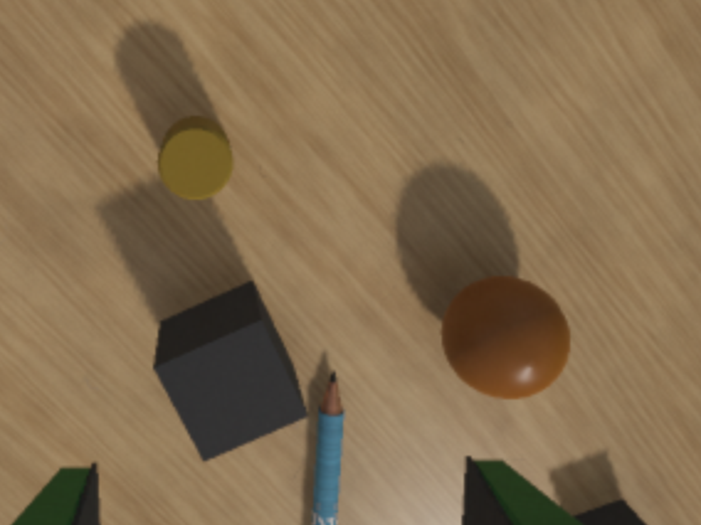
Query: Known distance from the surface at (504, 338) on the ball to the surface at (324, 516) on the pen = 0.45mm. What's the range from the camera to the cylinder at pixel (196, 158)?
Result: 221mm
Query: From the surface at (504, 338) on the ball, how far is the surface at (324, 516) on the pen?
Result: Roughly 106mm. The 0.45mm figure must have the wrong number or unit.
